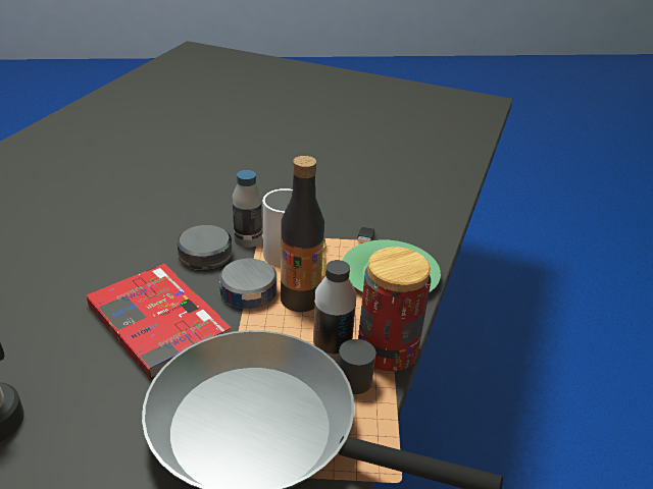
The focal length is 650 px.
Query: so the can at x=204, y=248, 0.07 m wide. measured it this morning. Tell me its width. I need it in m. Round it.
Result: 0.07 m.
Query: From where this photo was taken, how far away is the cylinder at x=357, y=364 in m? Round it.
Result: Around 0.68 m.
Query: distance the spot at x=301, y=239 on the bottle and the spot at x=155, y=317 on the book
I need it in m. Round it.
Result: Around 0.2 m.
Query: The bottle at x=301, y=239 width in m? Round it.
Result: Around 0.05 m.
